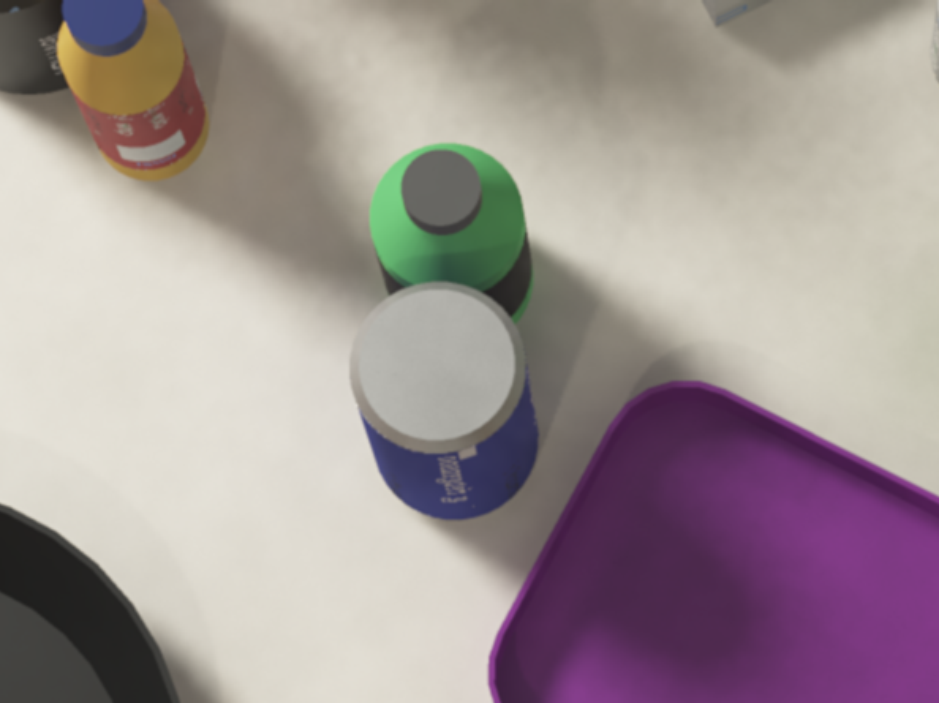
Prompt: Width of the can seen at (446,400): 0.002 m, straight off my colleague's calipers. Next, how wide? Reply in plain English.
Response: It looks closer to 0.06 m, so I'd double-check that 0.002 m.

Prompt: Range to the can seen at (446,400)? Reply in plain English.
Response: About 1.63 m from the camera.

